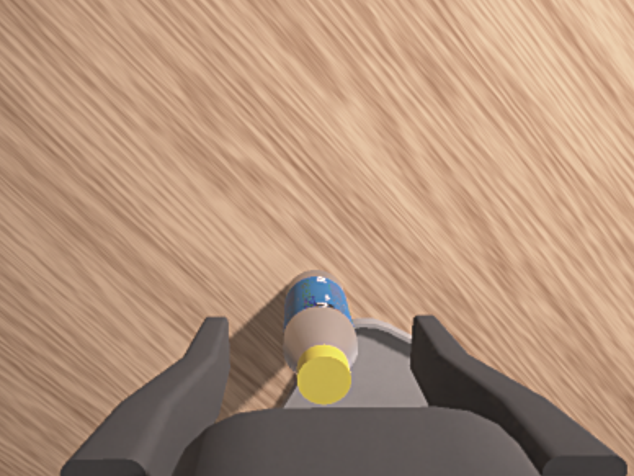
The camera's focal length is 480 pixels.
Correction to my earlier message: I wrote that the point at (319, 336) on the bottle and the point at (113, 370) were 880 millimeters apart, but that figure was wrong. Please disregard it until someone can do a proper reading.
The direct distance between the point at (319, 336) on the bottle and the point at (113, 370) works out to 206 millimeters.
